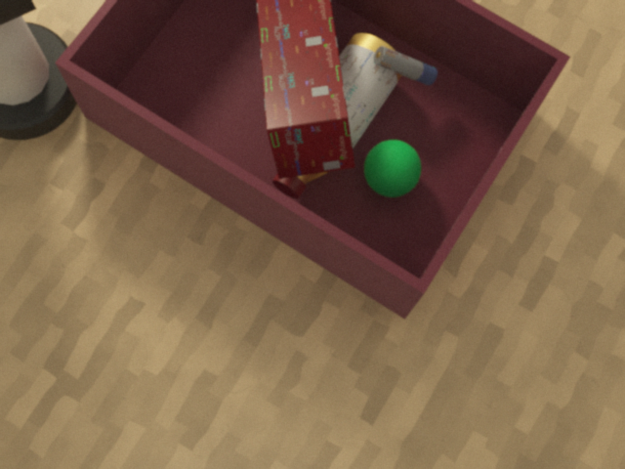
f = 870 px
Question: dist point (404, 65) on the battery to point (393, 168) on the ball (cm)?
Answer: Around 10.1 cm

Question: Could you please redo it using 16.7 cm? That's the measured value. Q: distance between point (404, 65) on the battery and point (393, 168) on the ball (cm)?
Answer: 16.7 cm

